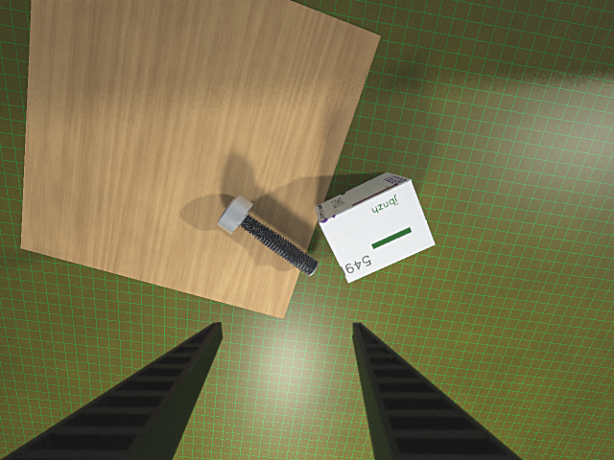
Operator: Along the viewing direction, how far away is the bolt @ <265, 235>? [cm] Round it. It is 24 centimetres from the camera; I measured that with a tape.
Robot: 24 centimetres.
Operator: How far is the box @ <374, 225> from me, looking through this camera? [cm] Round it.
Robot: 20 centimetres.
